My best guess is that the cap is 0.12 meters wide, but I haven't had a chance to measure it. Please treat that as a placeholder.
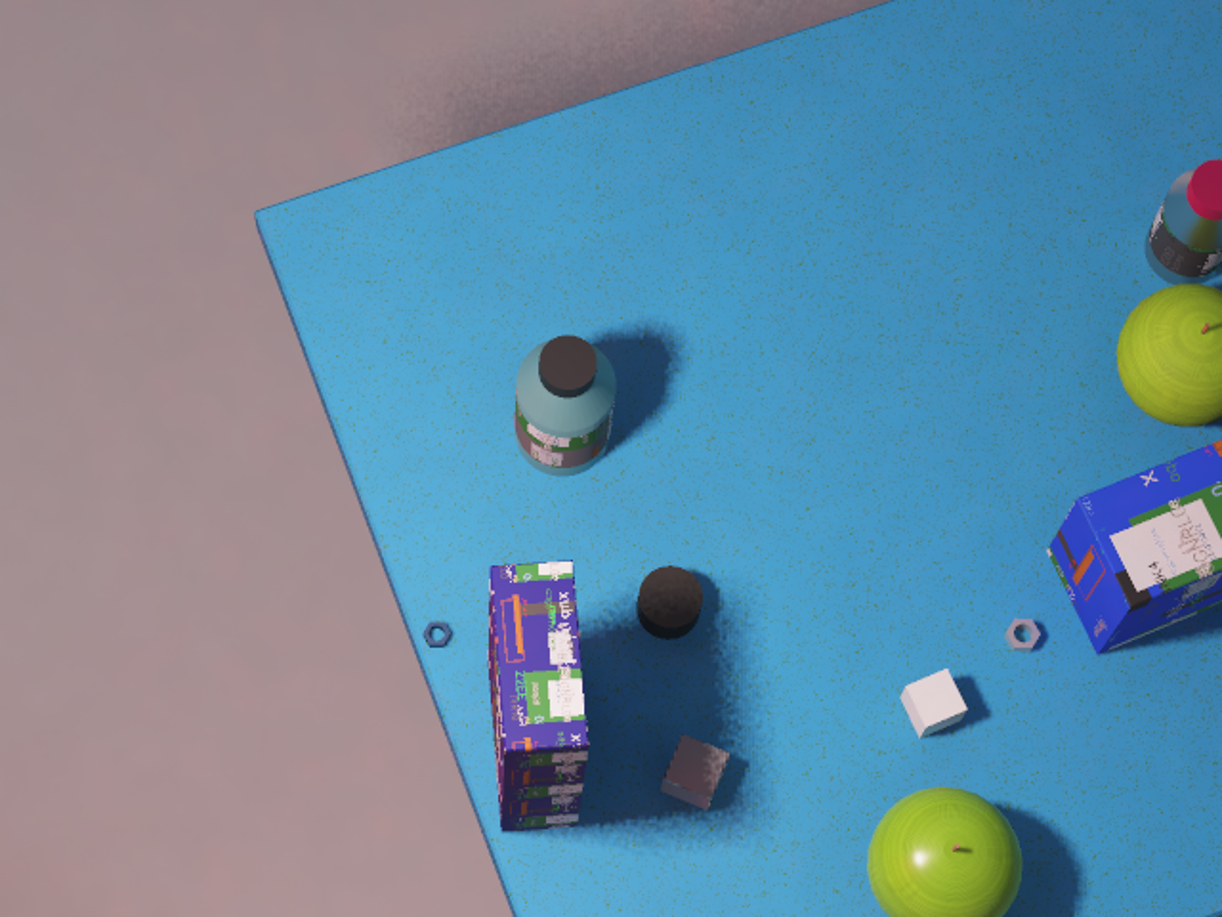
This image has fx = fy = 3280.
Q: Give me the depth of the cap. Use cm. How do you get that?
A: Actual size ≈ 3.3 cm
Edge pixels: (638, 595), (699, 610)
Apparent size = sqrt((699 - 638)^2 + (610 - 595)^2) = 63 px
Depth = focal length * actual size / apparent size = 3280 * 3.3 / 63 = 171.8 cm
